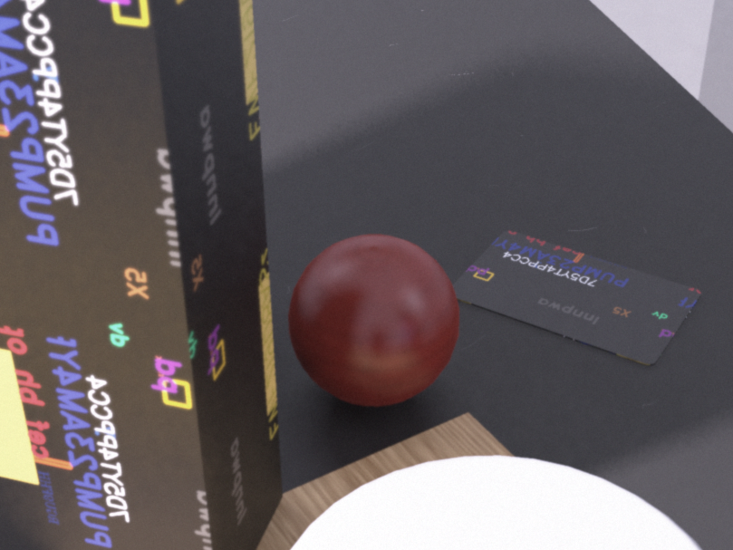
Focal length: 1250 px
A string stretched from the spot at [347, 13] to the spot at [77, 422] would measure 43.3 cm.
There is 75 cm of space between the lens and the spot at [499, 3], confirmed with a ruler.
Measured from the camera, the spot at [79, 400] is 33.6 cm away.
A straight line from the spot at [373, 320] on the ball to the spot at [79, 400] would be 11.3 cm long.
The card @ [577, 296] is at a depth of 50.5 cm.
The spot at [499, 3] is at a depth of 75 cm.
